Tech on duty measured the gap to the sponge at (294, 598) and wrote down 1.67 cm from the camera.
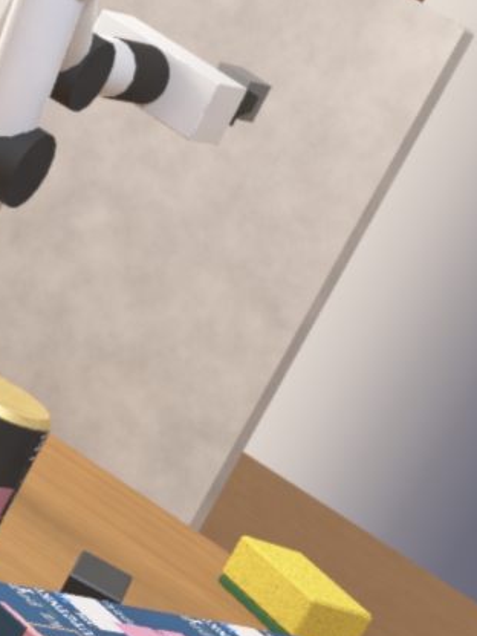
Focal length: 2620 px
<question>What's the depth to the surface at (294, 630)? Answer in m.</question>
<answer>1.66 m from the camera.</answer>
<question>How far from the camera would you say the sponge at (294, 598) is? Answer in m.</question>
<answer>Roughly 1.67 m. The 1.67 cm figure must have the wrong number or unit.</answer>
